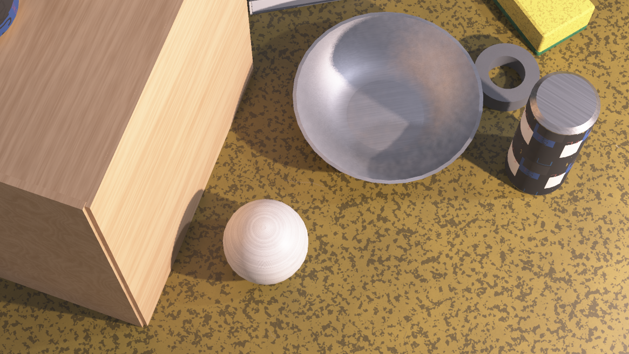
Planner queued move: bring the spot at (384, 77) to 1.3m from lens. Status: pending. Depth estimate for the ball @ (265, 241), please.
I'd estimate 0.922m.
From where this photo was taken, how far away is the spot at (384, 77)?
The spot at (384, 77) sits about 1.045m away.
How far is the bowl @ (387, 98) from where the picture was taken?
The bowl @ (387, 98) sits about 1.038m away.
